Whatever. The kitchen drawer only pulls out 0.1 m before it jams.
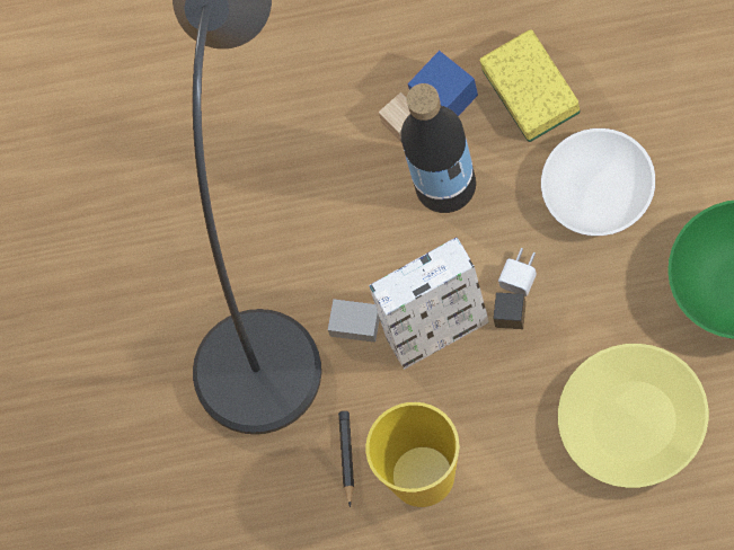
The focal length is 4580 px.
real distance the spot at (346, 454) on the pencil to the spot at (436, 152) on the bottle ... 0.3 m.
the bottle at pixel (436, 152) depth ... 4.3 m.
